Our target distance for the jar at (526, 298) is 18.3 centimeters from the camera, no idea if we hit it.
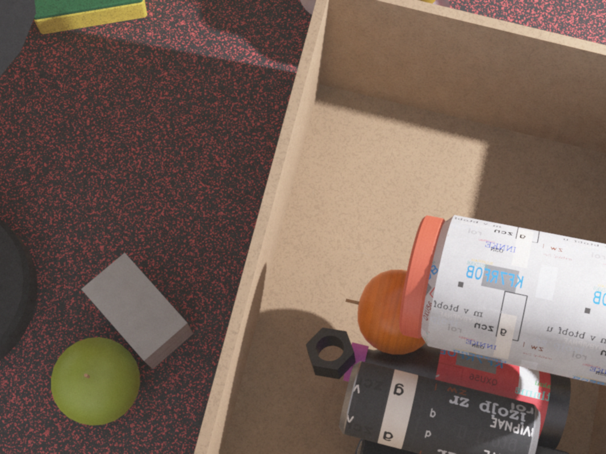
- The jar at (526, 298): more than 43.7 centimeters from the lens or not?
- Yep.
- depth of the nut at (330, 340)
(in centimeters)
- ~71.6 centimeters.
